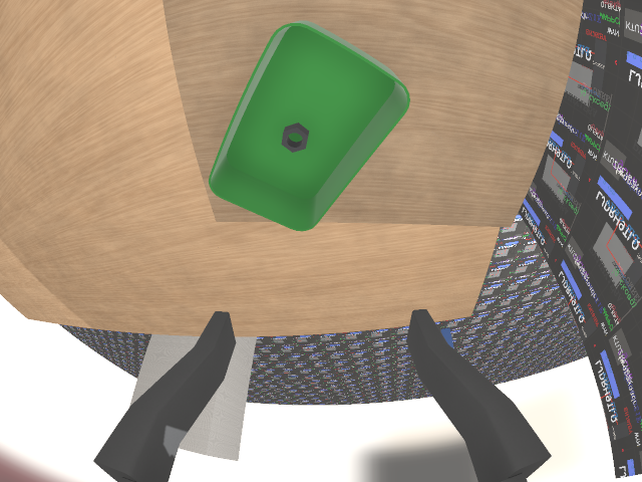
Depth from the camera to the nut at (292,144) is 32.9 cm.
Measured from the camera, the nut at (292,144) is 32.9 cm away.
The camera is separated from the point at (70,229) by 46.6 cm.
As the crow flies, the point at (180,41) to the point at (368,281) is 48.2 cm.
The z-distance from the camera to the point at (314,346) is 268.7 cm.
